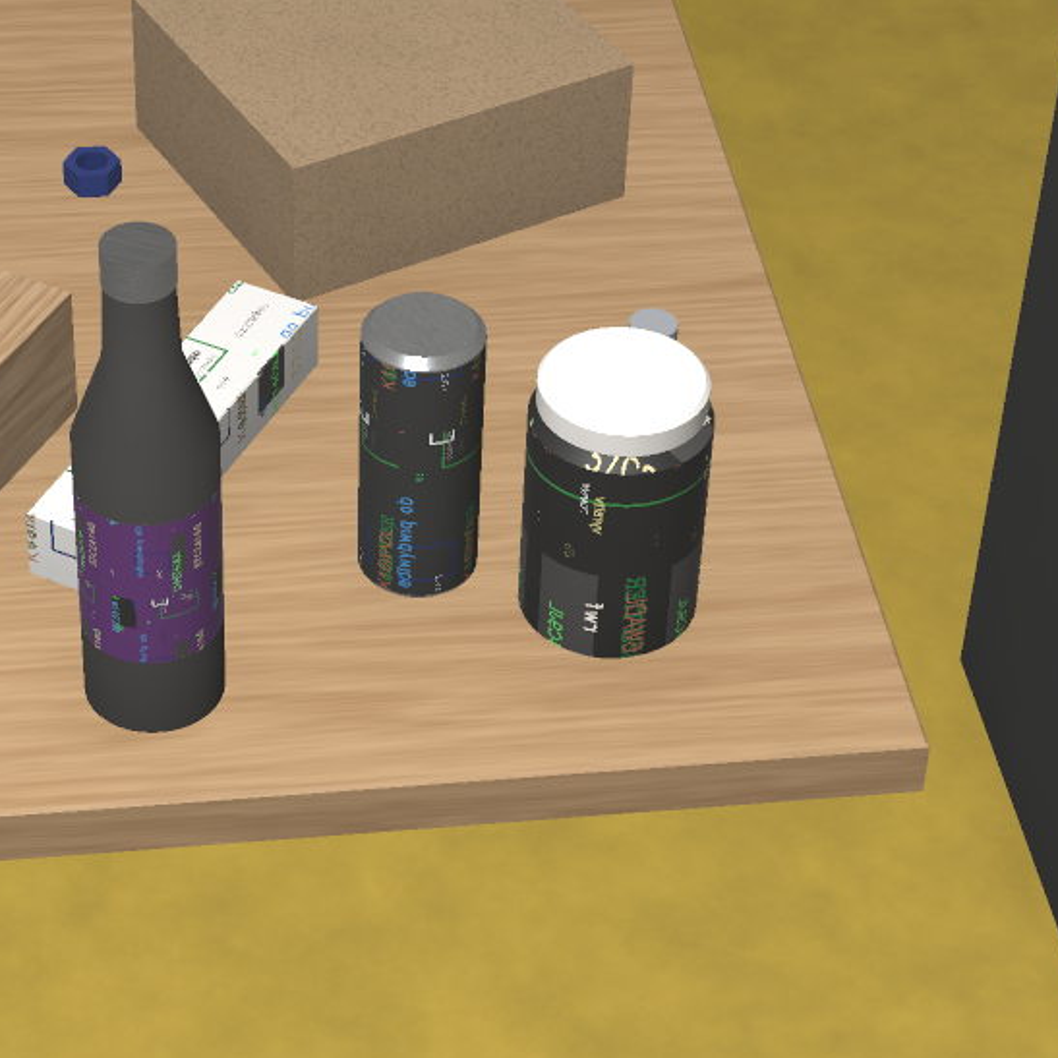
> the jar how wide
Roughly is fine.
8 centimetres
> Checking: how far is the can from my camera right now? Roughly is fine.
141 centimetres
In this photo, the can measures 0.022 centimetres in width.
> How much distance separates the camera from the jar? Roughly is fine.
137 centimetres
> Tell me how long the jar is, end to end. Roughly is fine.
14 centimetres
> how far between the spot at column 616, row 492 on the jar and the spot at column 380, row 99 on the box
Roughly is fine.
33 centimetres
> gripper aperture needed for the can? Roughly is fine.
0.022 centimetres can't be right. It looks like about 5 centimetres.
